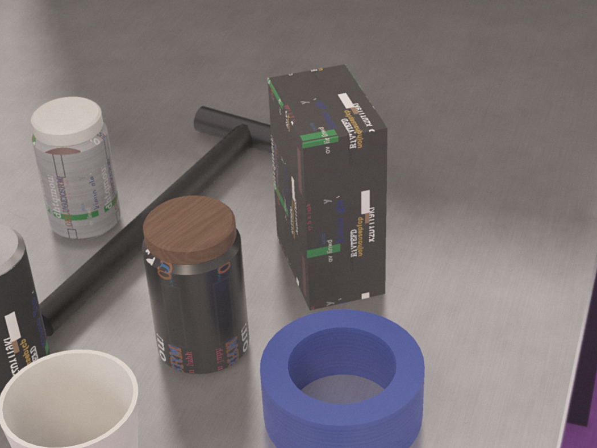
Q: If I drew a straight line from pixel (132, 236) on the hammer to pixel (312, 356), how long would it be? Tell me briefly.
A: Around 21.5 cm, point to point.
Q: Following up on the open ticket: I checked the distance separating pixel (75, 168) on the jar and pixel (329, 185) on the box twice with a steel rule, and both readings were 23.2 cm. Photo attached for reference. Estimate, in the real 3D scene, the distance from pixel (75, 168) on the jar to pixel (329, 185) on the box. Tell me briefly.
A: Straight line: 23.2 cm.
